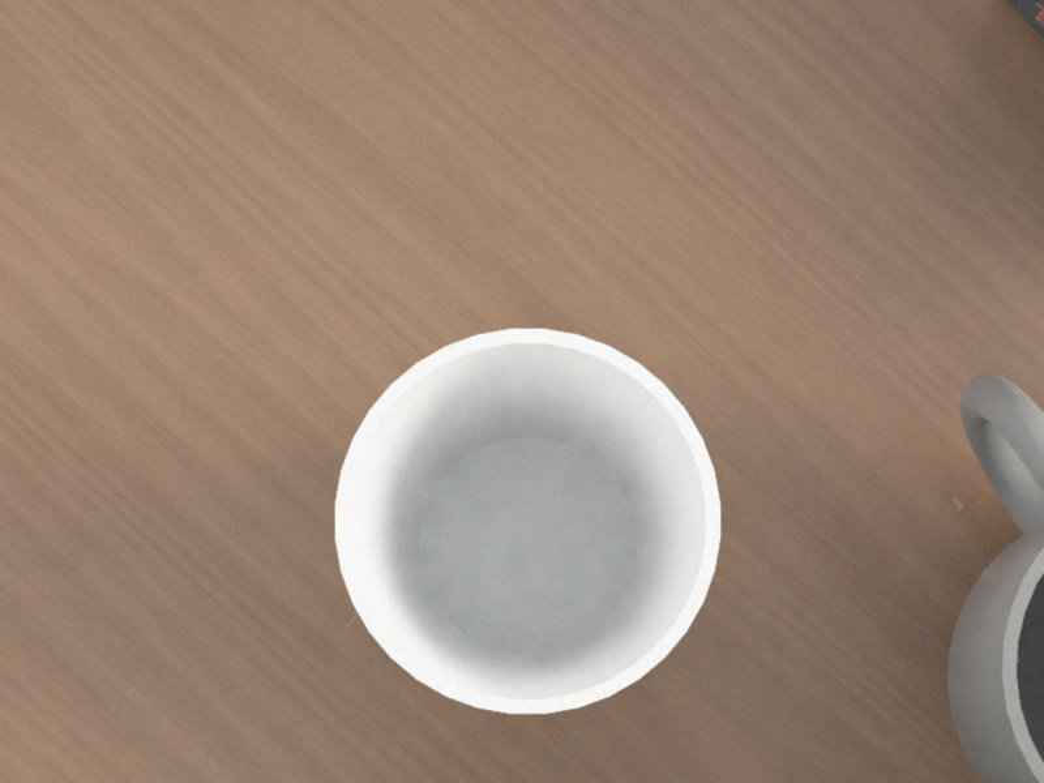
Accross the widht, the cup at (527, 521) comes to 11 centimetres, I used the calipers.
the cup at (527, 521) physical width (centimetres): 11
